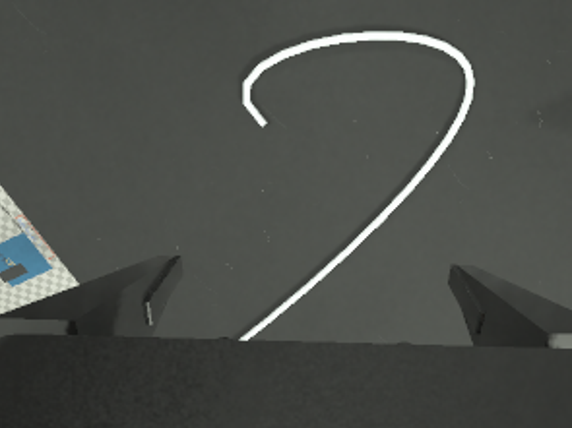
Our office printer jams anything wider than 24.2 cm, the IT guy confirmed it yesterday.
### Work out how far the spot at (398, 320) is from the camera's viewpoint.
39.5 cm.

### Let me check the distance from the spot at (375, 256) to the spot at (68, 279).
115.4 cm.

